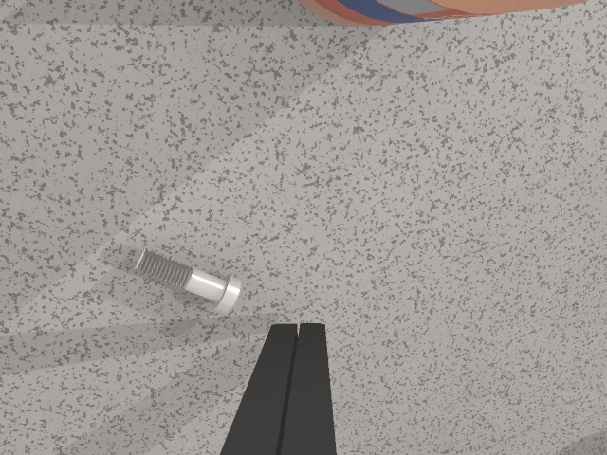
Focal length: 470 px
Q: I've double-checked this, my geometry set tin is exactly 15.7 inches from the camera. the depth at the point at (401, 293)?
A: Roughly 5.5 inches.
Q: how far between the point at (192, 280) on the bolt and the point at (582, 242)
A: My estimate is 4.7 inches.
